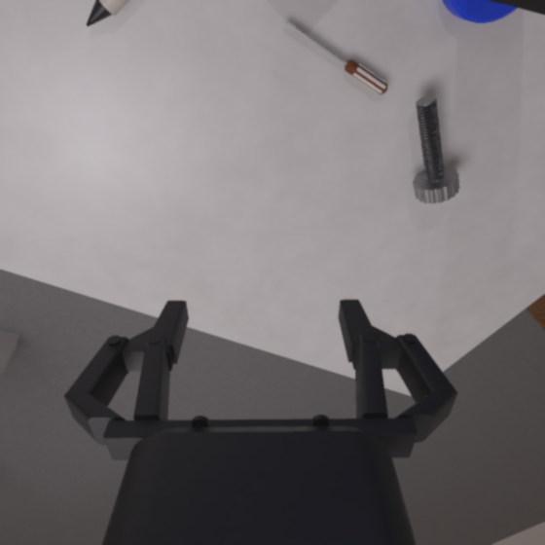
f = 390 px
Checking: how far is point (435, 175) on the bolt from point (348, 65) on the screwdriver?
around 151 millimetres
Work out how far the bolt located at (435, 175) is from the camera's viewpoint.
around 429 millimetres
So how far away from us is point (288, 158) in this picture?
around 433 millimetres
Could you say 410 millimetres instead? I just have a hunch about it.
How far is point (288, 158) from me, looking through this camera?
around 433 millimetres
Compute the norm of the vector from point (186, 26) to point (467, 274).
around 483 millimetres
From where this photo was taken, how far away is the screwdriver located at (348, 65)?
around 369 millimetres
